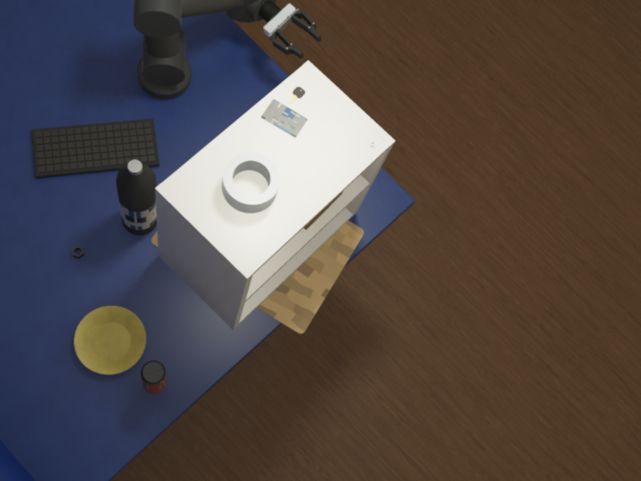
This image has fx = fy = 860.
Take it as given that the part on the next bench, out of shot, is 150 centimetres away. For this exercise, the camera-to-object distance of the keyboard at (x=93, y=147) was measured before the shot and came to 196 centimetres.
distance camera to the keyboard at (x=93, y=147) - 196 centimetres
